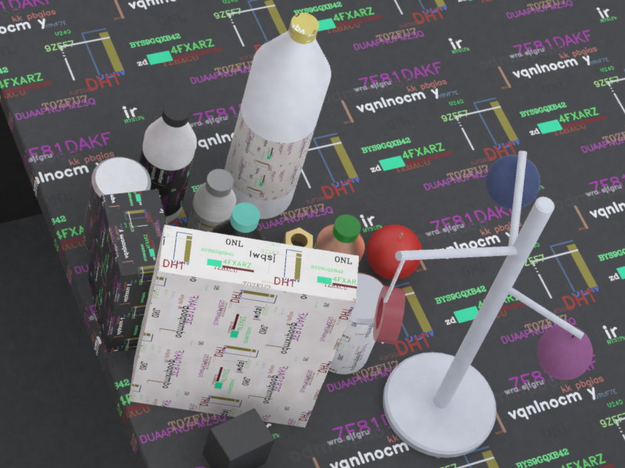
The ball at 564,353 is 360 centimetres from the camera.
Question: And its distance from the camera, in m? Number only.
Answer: 3.6

